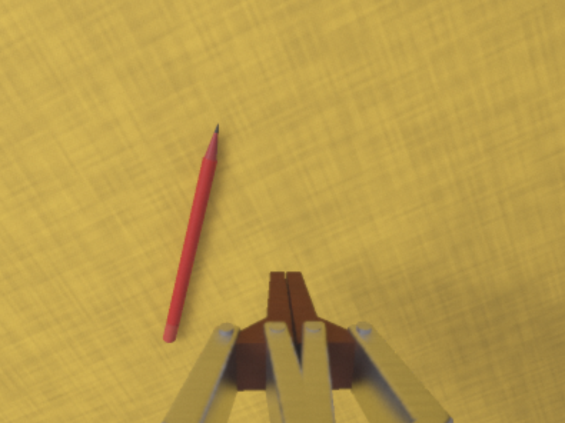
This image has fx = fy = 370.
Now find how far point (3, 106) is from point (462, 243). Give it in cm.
25.3

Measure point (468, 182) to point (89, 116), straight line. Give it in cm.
20.1

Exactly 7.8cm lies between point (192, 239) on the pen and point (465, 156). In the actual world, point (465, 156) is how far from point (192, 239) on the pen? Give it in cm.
7.8

